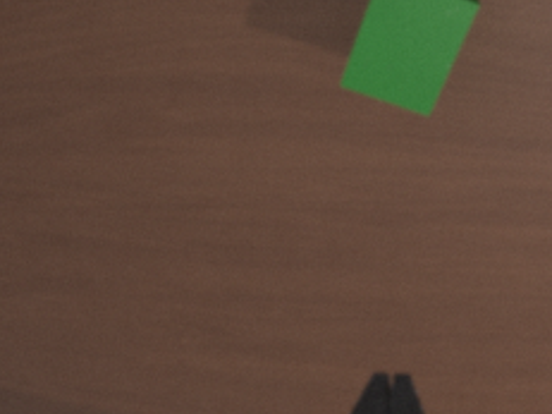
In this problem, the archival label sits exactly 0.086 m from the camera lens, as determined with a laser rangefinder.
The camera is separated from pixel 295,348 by 0.34 m.
